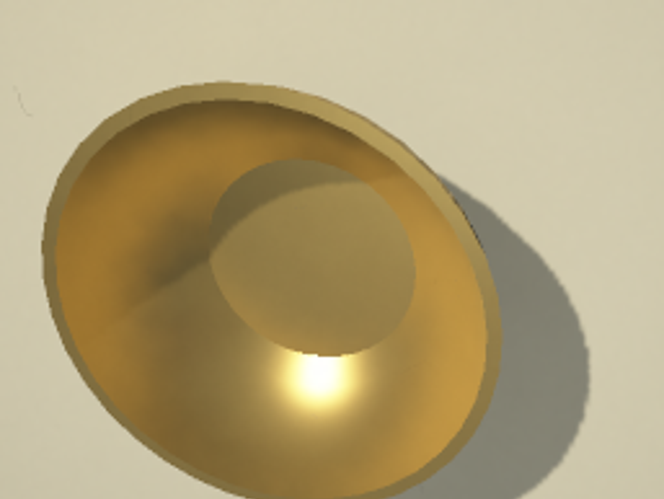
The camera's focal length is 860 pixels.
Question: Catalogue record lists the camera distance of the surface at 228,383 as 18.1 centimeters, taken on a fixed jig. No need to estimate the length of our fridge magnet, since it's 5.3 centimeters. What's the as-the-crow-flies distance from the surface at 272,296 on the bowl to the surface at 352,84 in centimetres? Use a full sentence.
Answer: The segment joining the surface at 272,296 on the bowl and the surface at 352,84 has a length of 4.6 centimeters.

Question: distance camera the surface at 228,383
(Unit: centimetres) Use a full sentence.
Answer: In camera coordinates, the surface at 228,383 has a depth of 18.1 centimeters.

